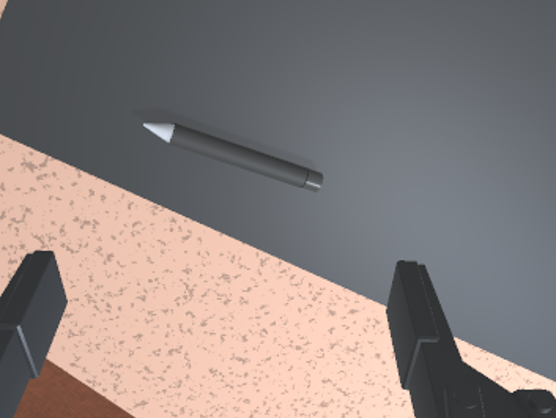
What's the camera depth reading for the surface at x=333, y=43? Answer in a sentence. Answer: Measured from the camera, the surface at x=333, y=43 is 34.3 cm away.
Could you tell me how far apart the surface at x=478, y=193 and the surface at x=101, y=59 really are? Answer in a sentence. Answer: Taking depth into account, the surface at x=478, y=193 and the surface at x=101, y=59 are 27.9 cm apart.
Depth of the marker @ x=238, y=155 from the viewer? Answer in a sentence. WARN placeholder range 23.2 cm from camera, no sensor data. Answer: The distance between the lens and the marker @ x=238, y=155 is 35.6 cm.
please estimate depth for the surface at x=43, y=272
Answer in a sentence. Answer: The surface at x=43, y=272 has a depth from the camera of 13.8 cm.
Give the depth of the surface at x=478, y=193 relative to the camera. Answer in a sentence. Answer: In camera coordinates, the surface at x=478, y=193 has a depth of 41.2 cm.
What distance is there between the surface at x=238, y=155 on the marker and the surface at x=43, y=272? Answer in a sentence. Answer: Measured point to point, the surface at x=238, y=155 on the marker and the surface at x=43, y=272 are 22.7 cm apart.
